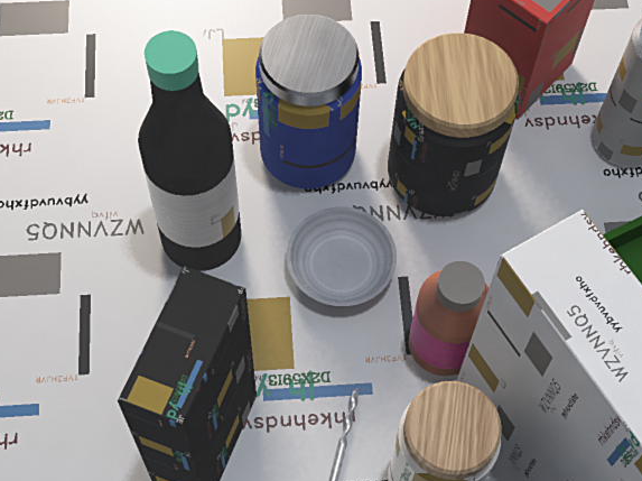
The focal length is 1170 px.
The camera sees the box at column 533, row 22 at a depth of 0.825 metres.
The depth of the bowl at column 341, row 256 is 0.867 metres.
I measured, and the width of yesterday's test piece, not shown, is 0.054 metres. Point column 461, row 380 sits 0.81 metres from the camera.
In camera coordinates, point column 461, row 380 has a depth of 0.81 metres.
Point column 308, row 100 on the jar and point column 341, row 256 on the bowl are 0.134 metres apart.
